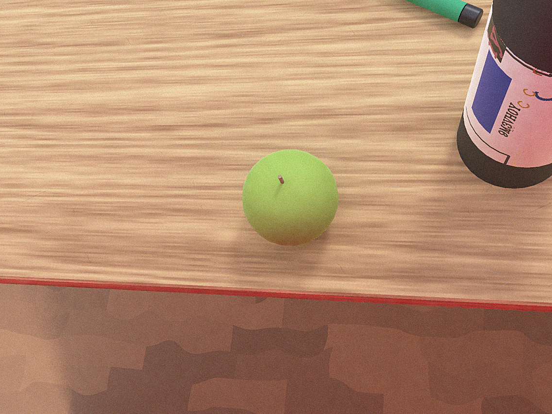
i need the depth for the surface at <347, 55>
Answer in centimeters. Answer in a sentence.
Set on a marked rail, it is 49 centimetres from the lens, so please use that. The camera is 49 centimetres from the surface at <347, 55>.
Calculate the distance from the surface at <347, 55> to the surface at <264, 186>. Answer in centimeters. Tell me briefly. 16.8 centimetres
